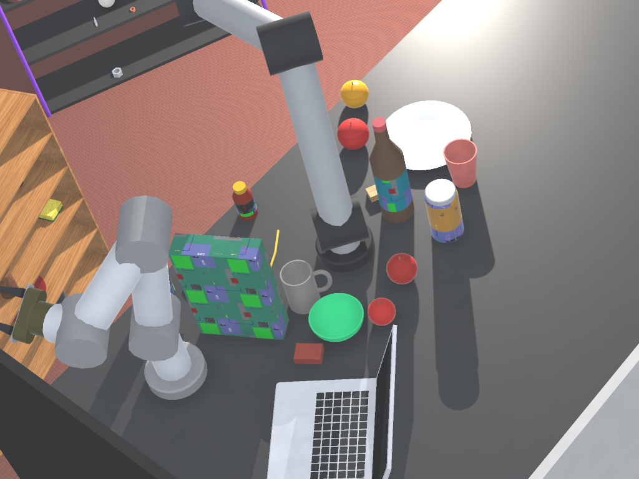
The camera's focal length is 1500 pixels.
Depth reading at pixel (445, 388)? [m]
About 3.13 m
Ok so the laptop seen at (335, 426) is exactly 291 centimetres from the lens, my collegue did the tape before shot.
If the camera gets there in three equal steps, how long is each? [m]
0.97 m
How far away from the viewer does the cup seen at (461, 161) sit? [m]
About 3.25 m
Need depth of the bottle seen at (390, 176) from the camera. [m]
About 3.09 m
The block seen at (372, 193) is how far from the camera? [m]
About 3.25 m
